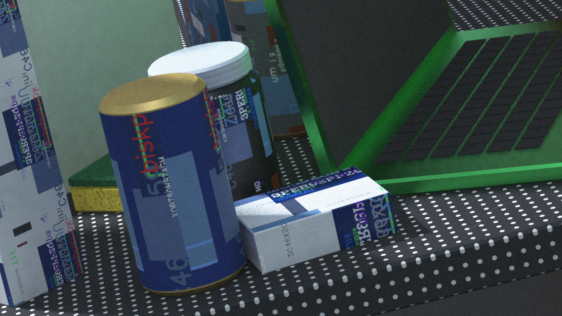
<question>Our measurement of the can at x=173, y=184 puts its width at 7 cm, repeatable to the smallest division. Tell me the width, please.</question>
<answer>7 cm</answer>
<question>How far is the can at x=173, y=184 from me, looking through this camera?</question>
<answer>About 139 cm</answer>
